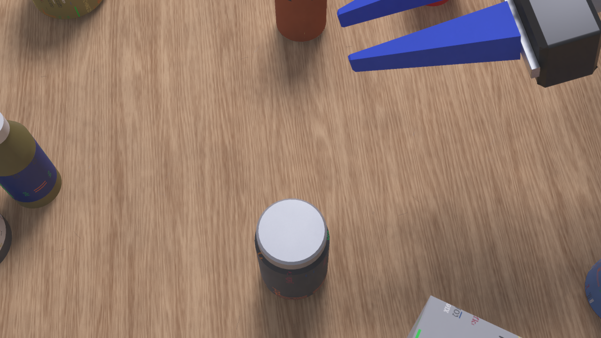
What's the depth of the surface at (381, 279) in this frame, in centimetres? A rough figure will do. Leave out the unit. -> 64
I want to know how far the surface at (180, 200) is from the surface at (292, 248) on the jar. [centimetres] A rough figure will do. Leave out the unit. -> 17
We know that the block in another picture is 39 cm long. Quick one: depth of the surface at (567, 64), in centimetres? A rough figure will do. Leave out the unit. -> 45
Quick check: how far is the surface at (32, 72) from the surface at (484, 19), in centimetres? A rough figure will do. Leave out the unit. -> 48
